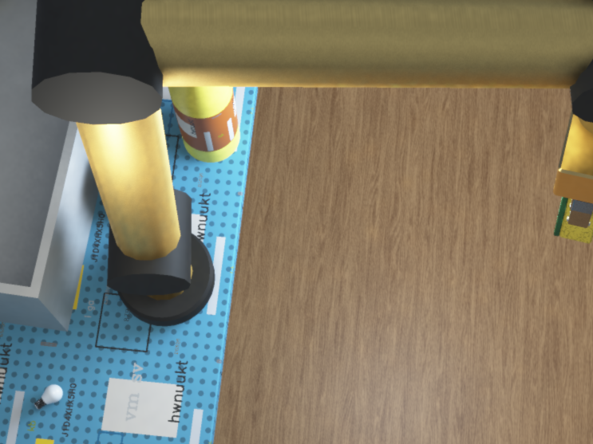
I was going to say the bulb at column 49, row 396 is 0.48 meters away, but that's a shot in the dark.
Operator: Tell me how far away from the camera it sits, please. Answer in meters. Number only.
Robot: 1.45
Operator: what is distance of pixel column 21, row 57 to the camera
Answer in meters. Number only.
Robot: 1.62
